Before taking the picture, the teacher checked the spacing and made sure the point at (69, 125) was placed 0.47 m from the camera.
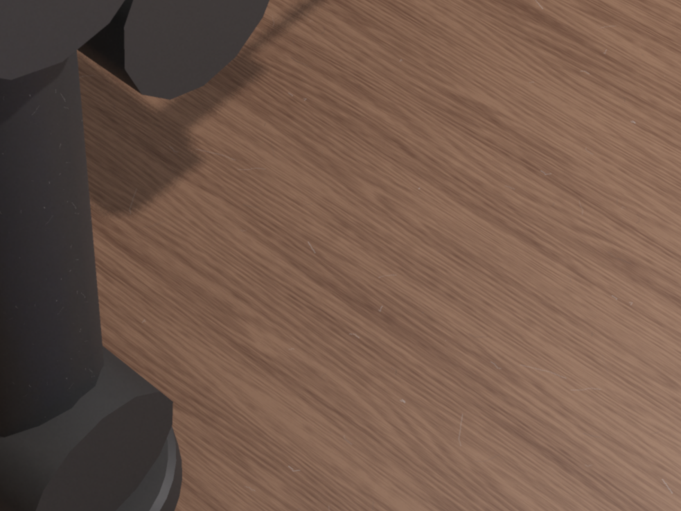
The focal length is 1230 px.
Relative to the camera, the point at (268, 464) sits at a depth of 0.74 m.
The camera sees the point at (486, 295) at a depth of 0.8 m.
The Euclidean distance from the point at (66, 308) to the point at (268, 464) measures 0.24 m.
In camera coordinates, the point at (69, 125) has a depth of 0.47 m.
